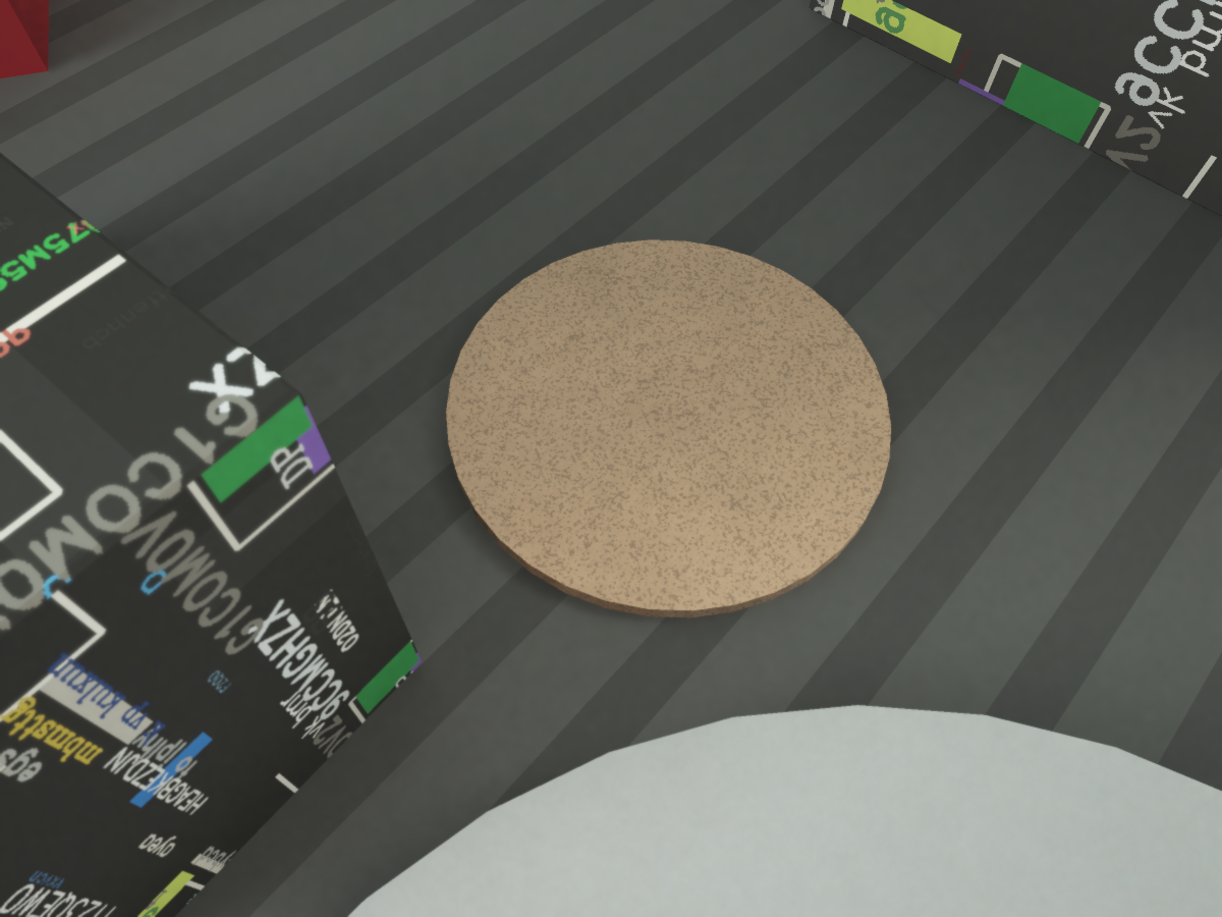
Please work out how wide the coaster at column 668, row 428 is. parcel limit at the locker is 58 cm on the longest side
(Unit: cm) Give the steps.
Distance from the camera ≈ 21.8 cm
Edges: (447, 421), (890, 436)
Size in the image = sqrt((890 - 447)^2 + (436 - 421)^2) = 443 px
Focal length ≈ 950 px
Actual size = distance from the camera * size in the image / focal length = 21.8 * 443 / 950 = 10.2 cm
